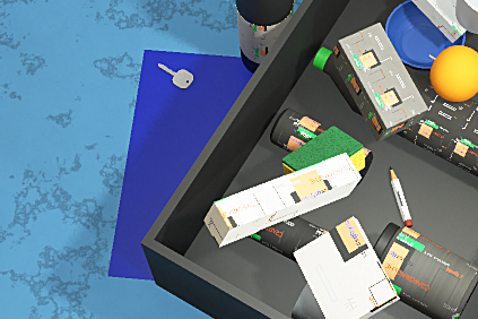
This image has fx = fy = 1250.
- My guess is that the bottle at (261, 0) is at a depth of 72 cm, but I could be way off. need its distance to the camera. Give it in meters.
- 1.58 m
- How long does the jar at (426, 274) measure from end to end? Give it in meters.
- 0.13 m
